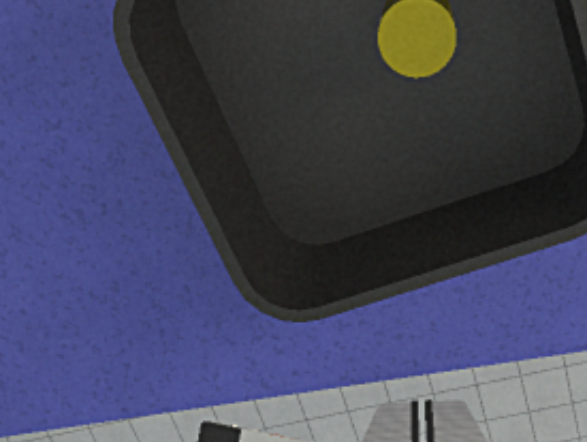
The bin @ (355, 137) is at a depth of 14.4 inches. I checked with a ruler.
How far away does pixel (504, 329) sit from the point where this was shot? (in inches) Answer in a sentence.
It's 15.5 inches away.

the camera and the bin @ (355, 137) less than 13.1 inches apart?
no

